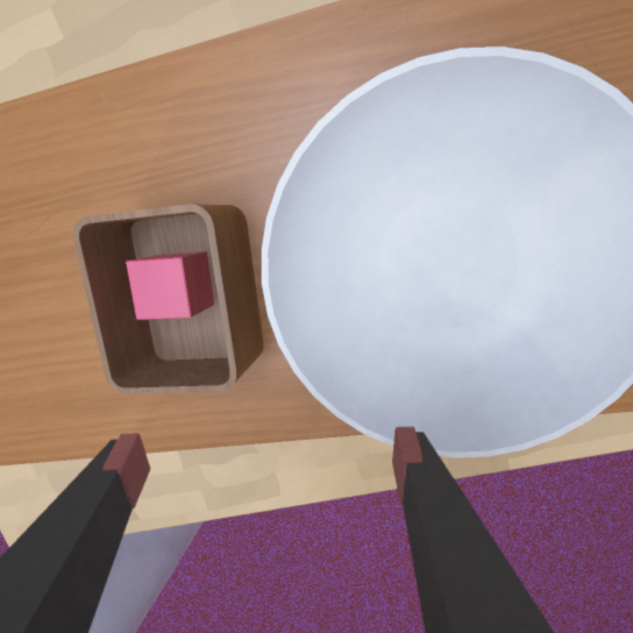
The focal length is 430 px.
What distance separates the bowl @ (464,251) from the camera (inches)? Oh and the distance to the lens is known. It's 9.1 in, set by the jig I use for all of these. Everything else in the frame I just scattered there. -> 9.1
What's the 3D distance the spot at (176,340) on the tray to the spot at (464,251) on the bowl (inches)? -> 7.2
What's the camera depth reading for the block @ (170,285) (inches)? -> 9.1
